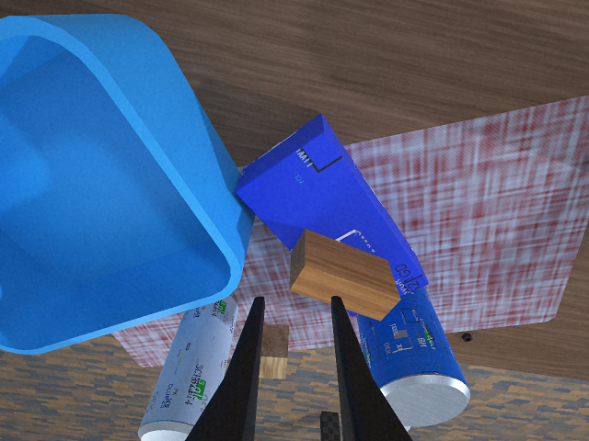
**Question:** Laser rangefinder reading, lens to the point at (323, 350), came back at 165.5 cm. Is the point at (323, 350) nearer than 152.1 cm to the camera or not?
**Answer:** Nope.

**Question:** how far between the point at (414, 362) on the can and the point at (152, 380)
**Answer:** It comes to 203.1 cm.

